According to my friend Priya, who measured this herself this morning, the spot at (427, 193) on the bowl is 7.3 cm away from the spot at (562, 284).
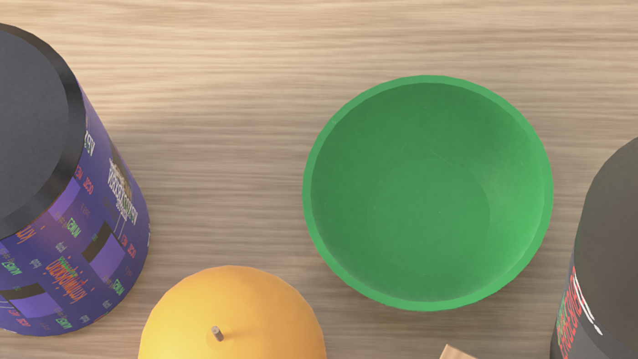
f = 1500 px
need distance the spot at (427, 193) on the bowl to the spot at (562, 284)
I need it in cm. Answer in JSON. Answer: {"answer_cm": 7.3}
